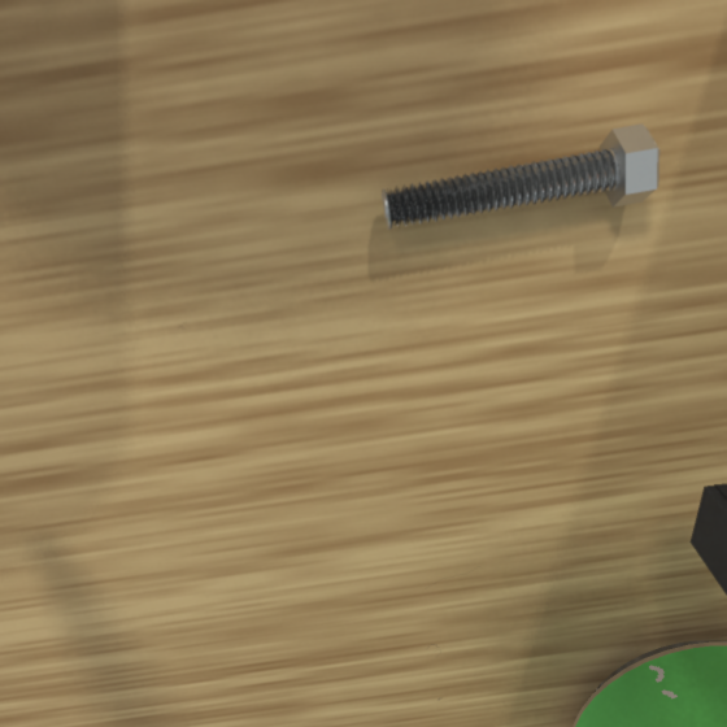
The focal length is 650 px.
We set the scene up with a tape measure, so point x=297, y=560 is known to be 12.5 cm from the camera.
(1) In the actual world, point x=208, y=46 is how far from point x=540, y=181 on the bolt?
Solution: 4.8 cm
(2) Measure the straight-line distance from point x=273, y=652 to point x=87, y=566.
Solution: 4.1 cm
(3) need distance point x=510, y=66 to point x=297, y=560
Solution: 9.2 cm
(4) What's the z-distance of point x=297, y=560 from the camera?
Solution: 12.5 cm
